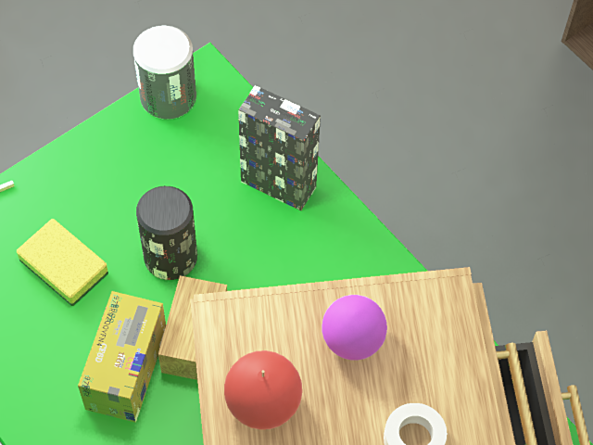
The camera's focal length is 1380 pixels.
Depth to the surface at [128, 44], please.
Approx. 2.78 meters
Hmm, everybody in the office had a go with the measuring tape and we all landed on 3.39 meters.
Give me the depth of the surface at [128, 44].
3.39 meters
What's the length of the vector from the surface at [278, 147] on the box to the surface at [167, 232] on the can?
Approx. 0.21 meters
